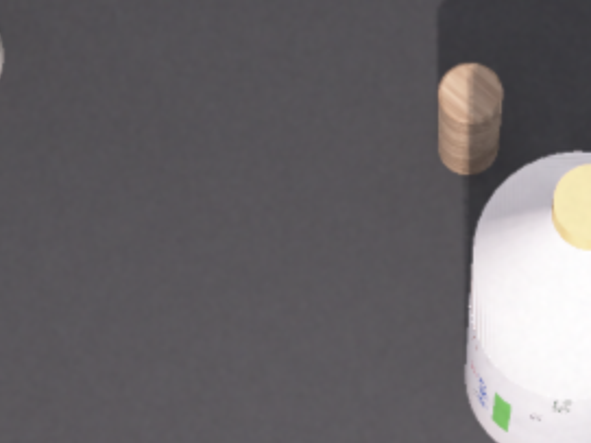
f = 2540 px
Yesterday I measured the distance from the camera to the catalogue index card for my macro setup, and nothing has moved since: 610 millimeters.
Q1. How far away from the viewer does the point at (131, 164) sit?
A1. 1293 millimeters.

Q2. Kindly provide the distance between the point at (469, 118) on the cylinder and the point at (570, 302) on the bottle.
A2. 223 millimeters.

